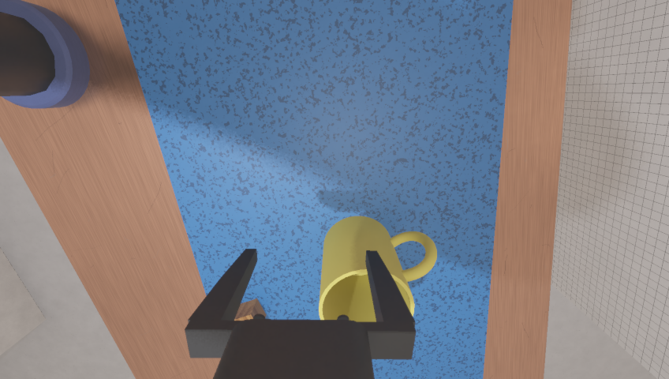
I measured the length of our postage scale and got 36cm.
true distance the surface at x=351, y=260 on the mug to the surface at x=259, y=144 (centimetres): 15
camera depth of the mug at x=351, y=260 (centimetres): 23.6
